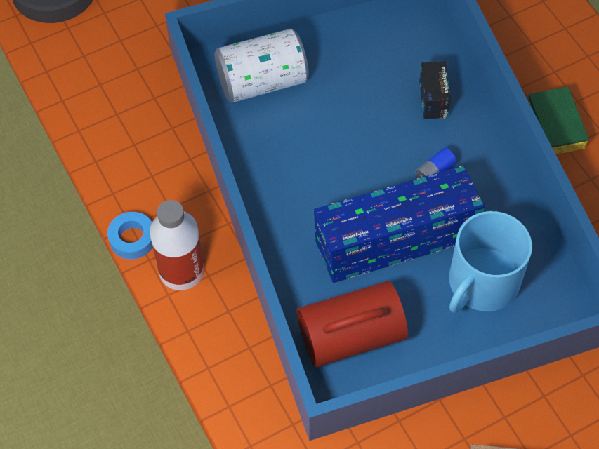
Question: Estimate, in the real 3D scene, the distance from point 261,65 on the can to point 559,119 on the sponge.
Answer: About 0.4 metres.

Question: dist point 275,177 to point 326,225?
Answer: It comes to 0.15 metres.

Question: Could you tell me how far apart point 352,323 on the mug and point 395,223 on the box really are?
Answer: Approximately 0.16 metres.

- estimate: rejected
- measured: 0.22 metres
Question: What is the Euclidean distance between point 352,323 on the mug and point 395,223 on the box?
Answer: I get 0.22 metres.

